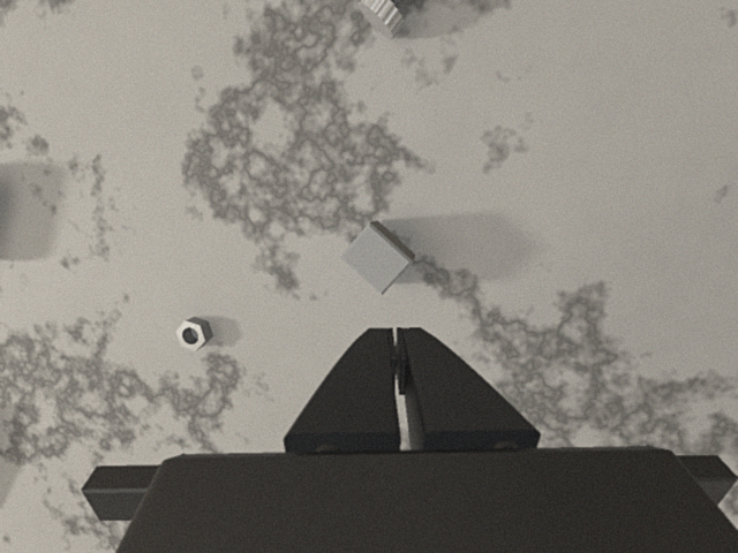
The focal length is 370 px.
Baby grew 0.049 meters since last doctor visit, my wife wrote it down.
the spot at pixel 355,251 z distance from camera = 0.199 meters
